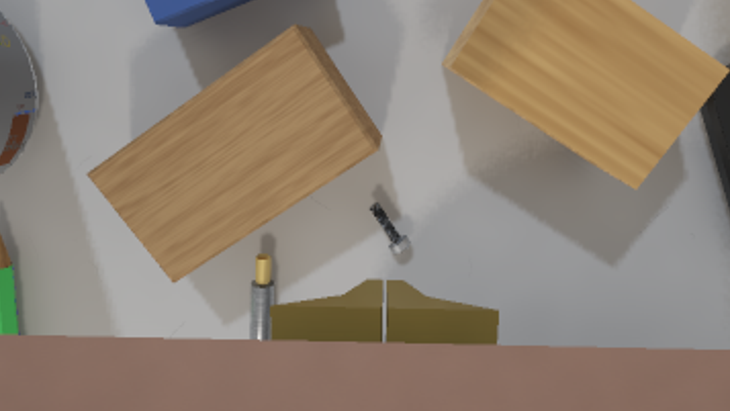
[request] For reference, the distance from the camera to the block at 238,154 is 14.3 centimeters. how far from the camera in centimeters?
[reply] 14.3 centimeters
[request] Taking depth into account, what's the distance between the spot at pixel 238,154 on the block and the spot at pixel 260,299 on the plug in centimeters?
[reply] 5.3 centimeters
